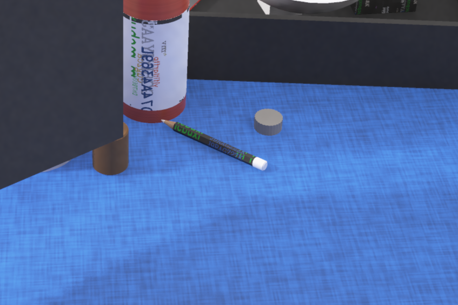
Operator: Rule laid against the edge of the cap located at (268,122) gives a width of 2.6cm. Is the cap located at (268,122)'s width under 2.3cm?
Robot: no
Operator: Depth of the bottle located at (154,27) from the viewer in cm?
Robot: The distance between the lens and the bottle located at (154,27) is 100.2cm.
